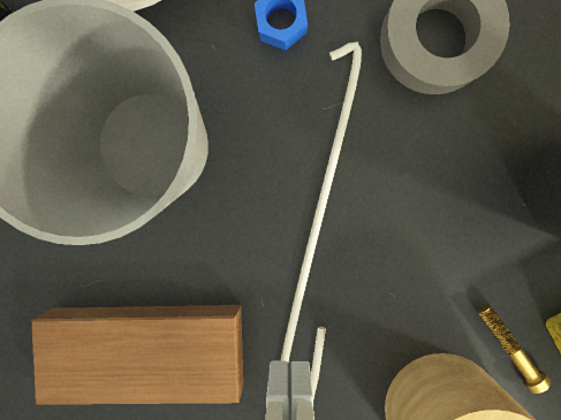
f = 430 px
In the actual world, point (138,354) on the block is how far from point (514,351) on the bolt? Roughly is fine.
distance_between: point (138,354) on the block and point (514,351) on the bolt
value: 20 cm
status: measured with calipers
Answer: 20 cm
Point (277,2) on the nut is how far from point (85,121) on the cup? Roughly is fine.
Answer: 12 cm
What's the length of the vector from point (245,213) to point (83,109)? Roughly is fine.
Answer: 10 cm
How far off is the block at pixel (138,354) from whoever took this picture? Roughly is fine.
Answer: 22 cm
